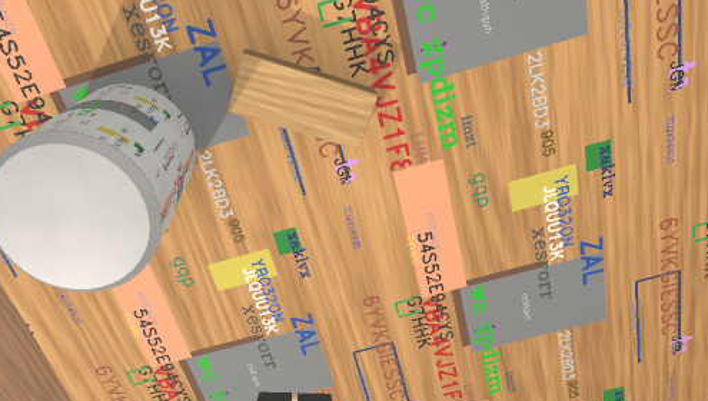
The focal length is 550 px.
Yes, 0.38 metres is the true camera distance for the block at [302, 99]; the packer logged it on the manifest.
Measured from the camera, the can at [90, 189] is 0.27 metres away.
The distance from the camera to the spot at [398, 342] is 0.502 metres.
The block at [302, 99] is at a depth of 0.38 metres.
